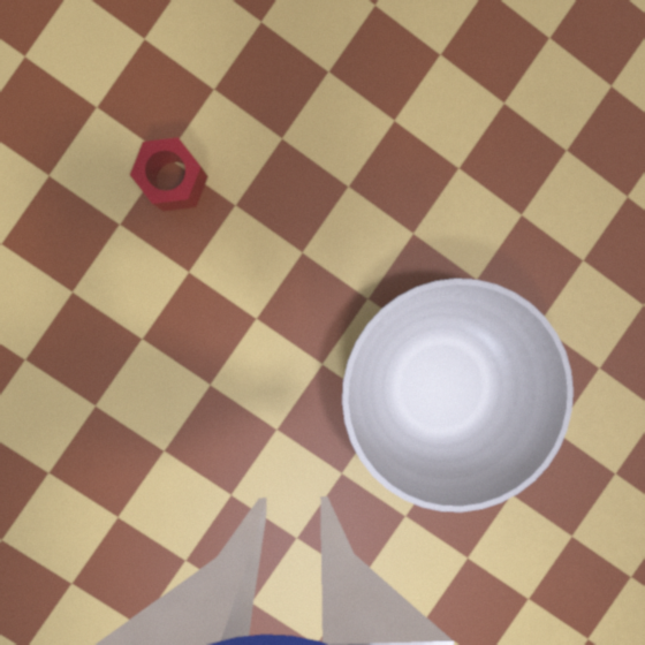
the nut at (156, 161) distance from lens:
21.8 centimeters.
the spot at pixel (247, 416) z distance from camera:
23.4 centimeters.
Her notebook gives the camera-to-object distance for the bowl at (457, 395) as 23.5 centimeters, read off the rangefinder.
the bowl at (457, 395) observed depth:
23.5 centimeters.
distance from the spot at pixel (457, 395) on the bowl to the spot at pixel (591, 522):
11.6 centimeters.
